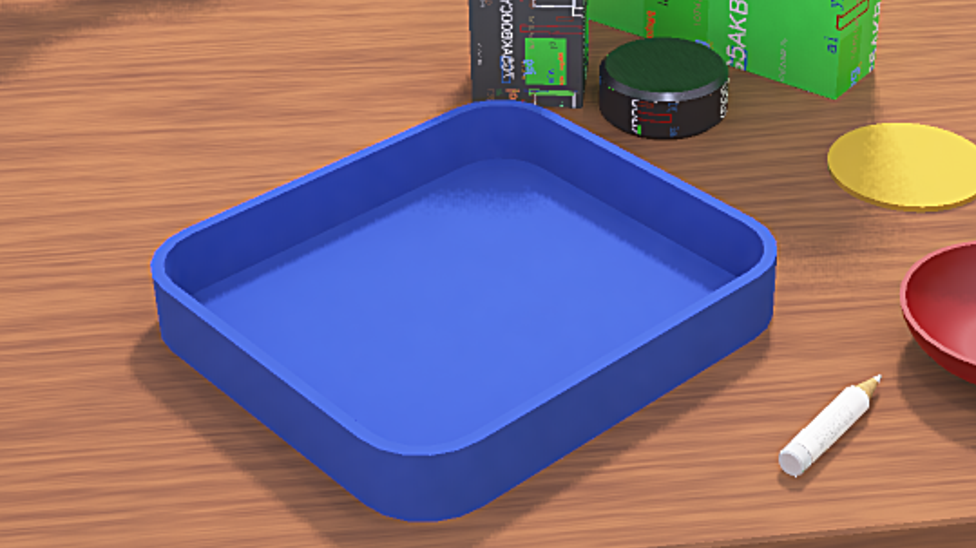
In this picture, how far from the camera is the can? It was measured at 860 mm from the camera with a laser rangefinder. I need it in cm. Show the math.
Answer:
Distance = 86.0 cm (as stated)
No estimate is needed, so the answer is 86.0 cm.
